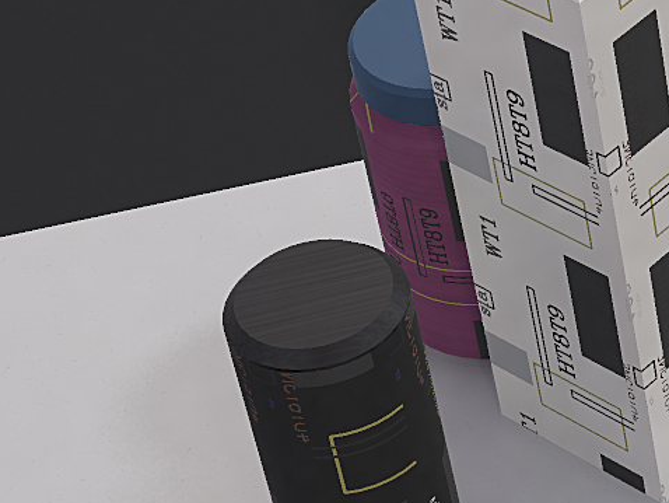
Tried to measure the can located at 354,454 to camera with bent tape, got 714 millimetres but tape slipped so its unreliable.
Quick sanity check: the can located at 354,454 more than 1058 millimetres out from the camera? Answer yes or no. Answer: no
